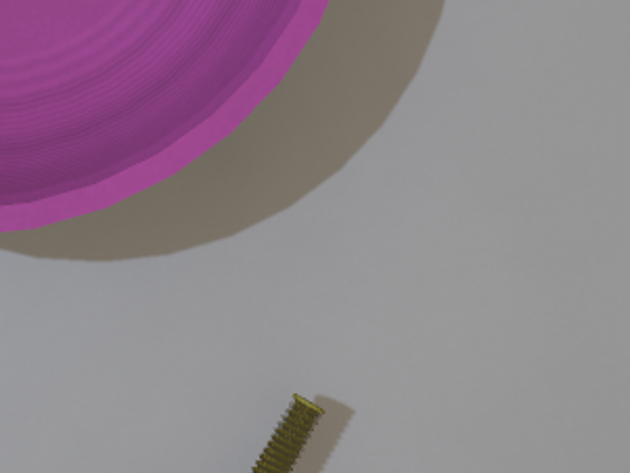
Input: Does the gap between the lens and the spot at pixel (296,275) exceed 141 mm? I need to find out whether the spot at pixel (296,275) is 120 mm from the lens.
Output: yes
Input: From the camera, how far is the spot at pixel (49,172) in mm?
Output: approx. 146 mm
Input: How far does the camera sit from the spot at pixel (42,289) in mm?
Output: approx. 162 mm
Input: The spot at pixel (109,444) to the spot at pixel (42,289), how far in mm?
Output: approx. 22 mm
